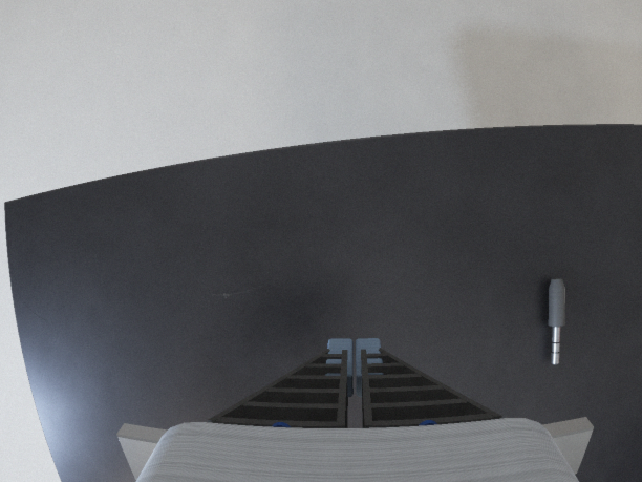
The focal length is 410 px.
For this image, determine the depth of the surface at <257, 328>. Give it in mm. About 248mm.
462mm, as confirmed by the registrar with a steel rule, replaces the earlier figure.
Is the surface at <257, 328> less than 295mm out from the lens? Nope.
